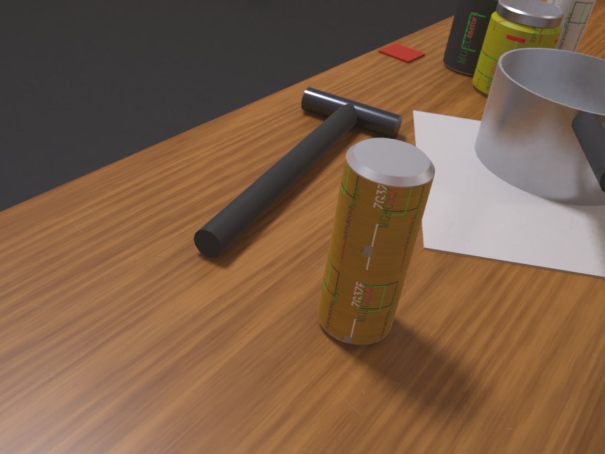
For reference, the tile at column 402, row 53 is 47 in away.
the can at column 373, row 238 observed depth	19.3 in
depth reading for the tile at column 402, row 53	47 in
